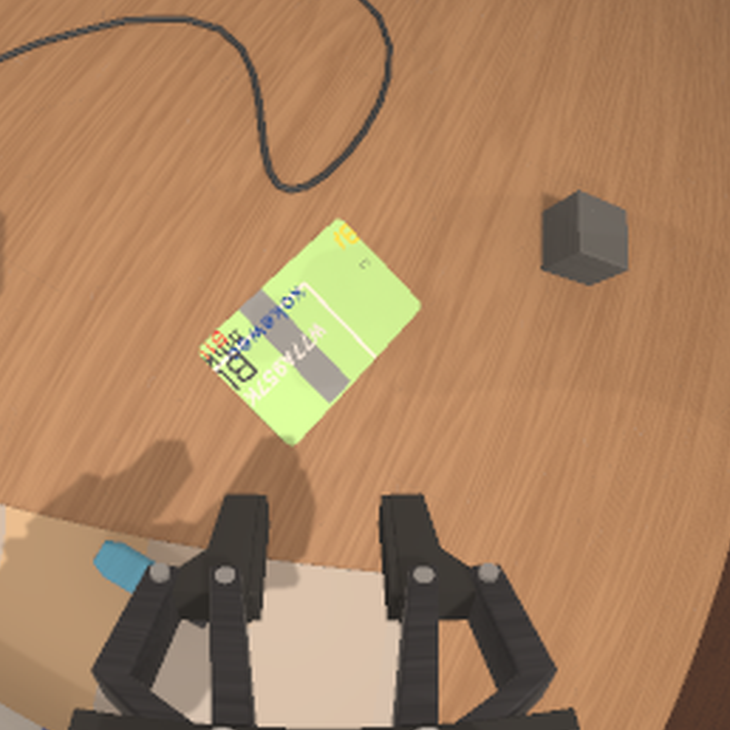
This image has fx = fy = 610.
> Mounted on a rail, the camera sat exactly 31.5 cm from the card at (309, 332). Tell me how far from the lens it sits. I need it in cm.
31.5 cm
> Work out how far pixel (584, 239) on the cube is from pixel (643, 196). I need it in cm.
About 13.4 cm
